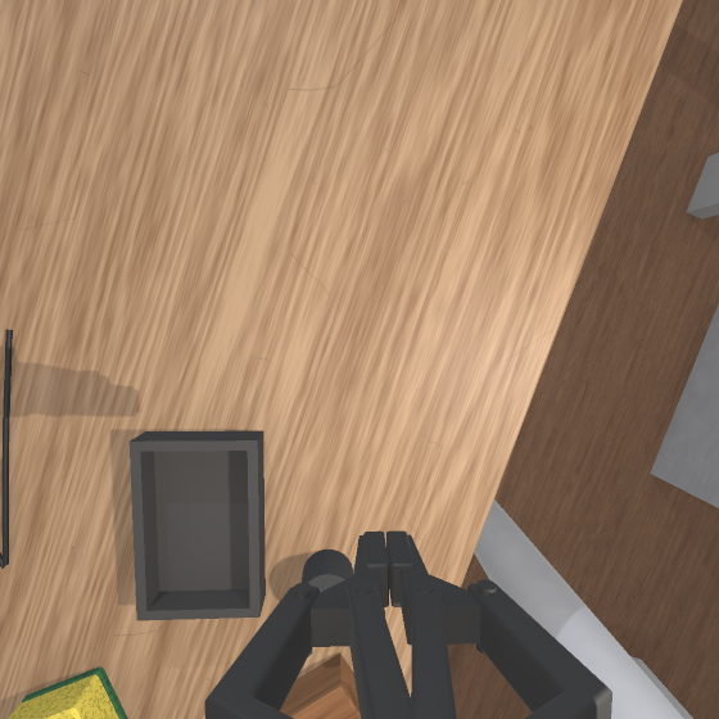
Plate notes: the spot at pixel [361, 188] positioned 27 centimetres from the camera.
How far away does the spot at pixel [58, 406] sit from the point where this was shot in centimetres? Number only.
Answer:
27.3
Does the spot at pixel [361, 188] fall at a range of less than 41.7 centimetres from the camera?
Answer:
yep
